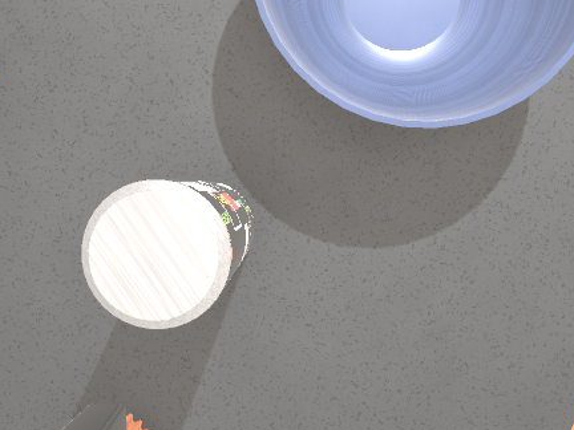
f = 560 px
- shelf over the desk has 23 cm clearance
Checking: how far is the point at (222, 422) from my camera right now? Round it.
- 33 cm
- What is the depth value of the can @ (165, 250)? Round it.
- 19 cm
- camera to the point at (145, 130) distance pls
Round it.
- 32 cm
